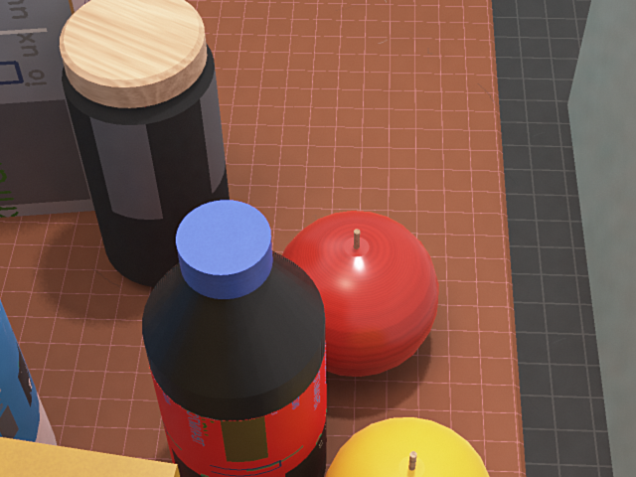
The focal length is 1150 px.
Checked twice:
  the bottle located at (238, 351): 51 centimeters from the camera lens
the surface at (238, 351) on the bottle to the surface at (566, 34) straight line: 176.1 centimeters
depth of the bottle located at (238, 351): 51 centimeters
